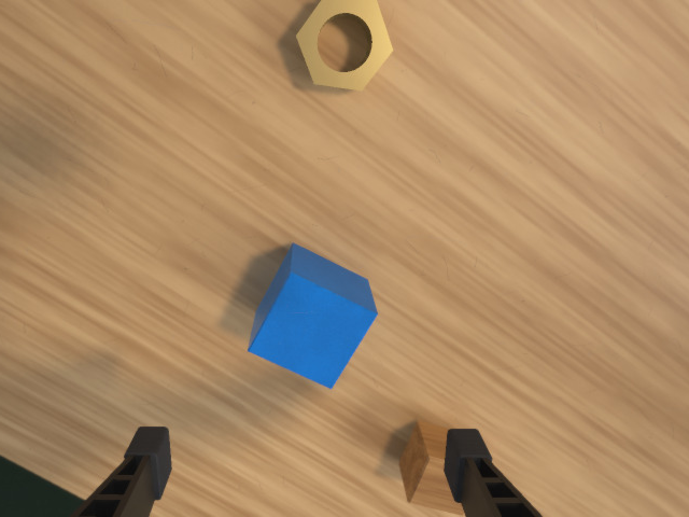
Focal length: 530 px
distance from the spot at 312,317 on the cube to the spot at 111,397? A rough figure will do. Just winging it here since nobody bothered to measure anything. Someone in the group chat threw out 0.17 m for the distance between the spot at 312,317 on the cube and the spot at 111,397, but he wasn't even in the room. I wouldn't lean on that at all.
0.13 m

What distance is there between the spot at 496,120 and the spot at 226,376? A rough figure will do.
0.17 m

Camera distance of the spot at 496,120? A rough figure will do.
0.23 m

